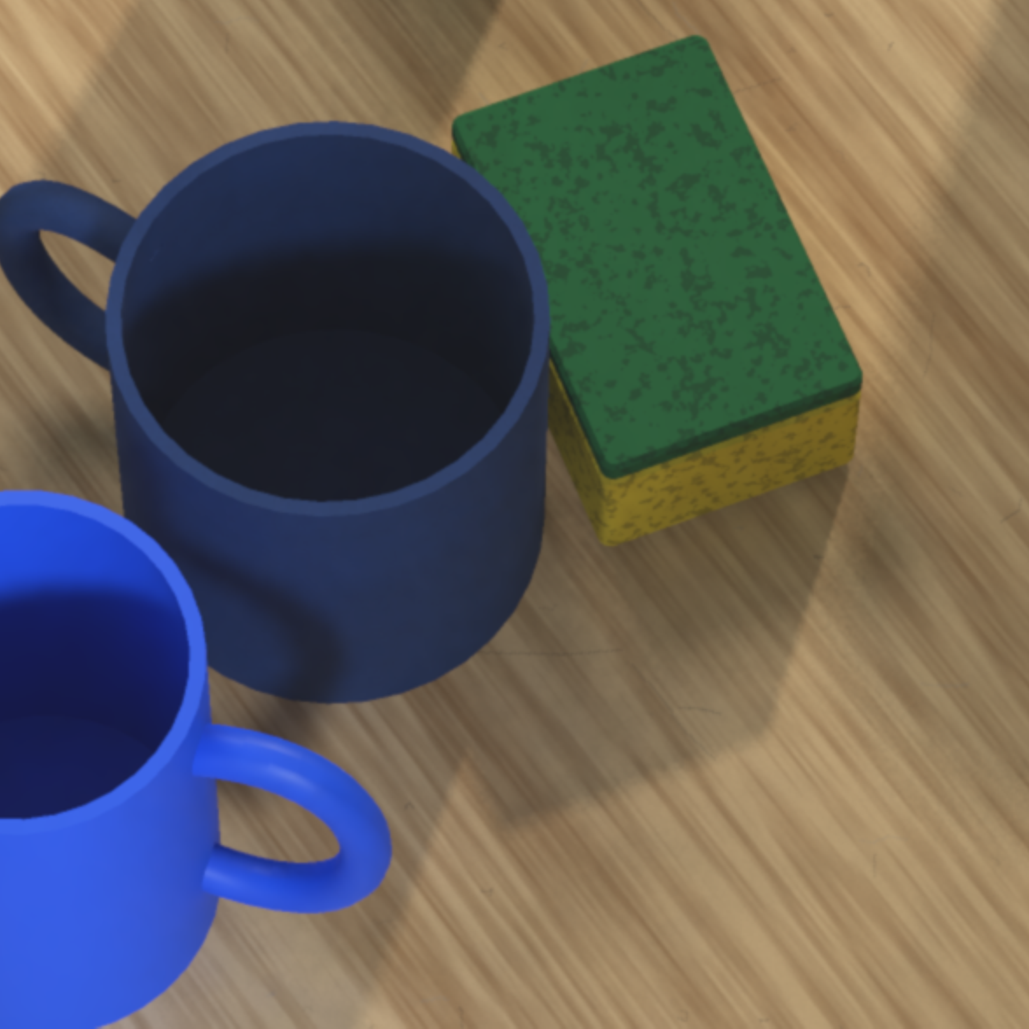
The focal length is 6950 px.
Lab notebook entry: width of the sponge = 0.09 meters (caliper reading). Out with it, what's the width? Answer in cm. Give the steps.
Physical size = 9.0 cm (as stated)
Answer: 9.0 cm
